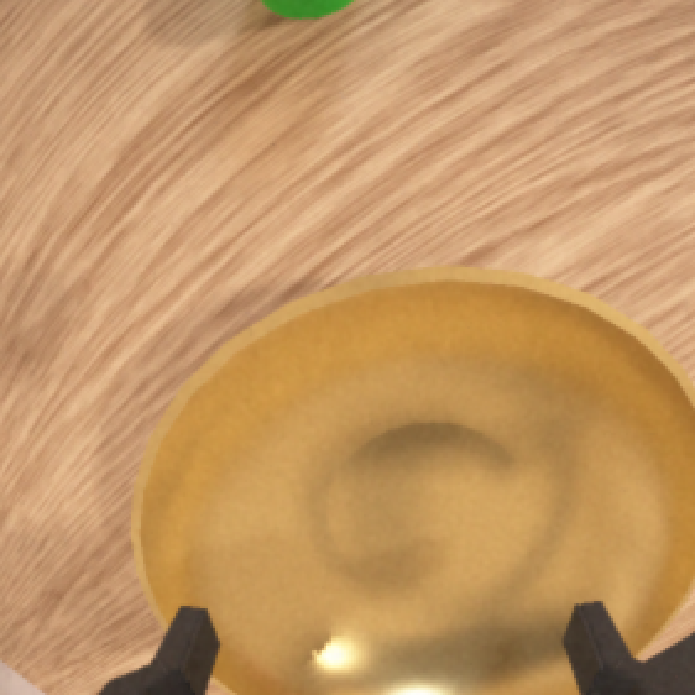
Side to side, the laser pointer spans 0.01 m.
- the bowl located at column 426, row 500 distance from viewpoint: 0.155 m
